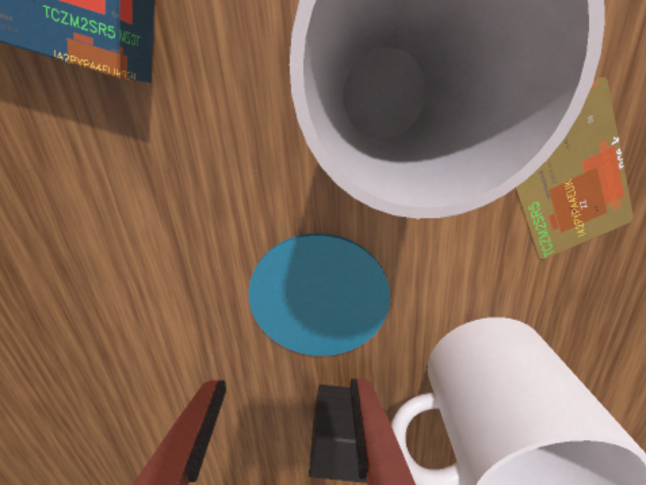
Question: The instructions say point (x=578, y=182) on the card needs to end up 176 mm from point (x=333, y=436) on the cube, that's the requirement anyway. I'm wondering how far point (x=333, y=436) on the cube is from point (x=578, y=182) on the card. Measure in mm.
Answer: Around 211 mm

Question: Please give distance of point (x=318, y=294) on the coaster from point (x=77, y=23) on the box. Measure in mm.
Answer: Around 172 mm

